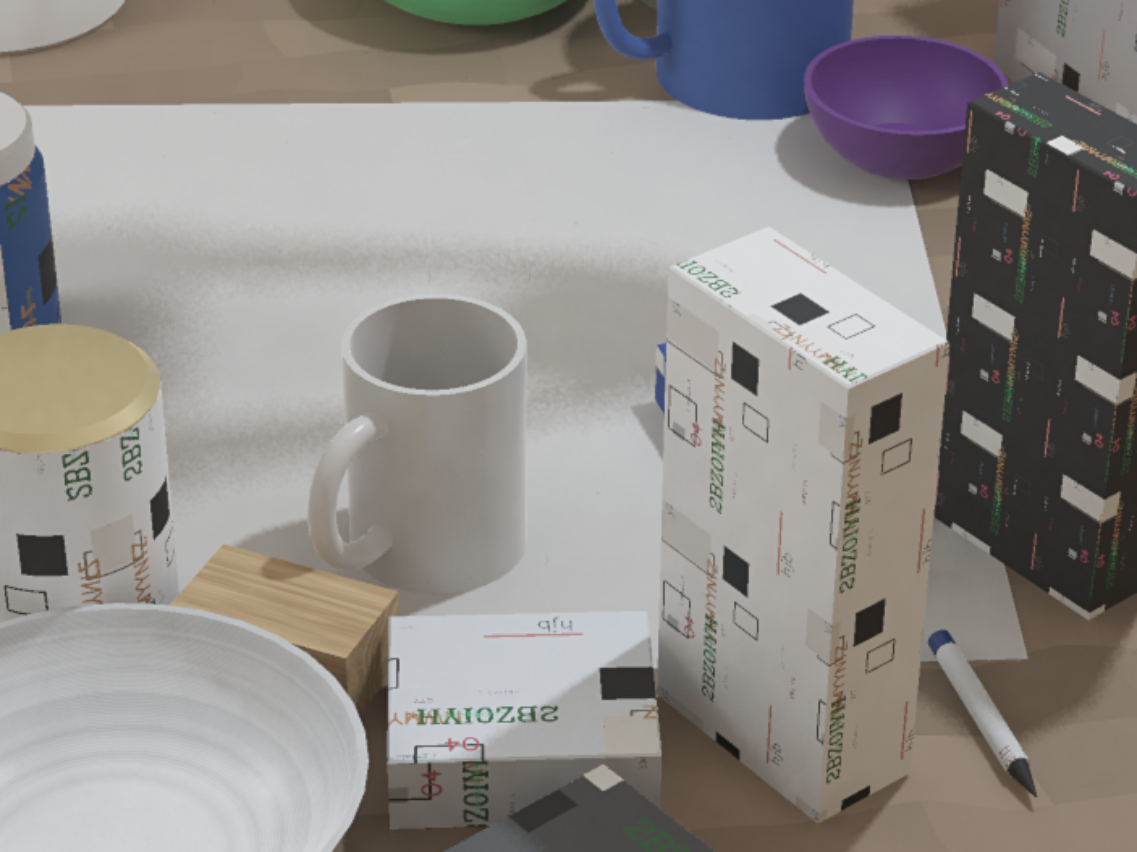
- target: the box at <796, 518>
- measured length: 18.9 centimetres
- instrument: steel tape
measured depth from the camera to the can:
103.2 centimetres.
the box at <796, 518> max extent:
18.9 centimetres.
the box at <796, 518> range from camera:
99.2 centimetres.
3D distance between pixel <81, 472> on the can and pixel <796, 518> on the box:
24 centimetres.
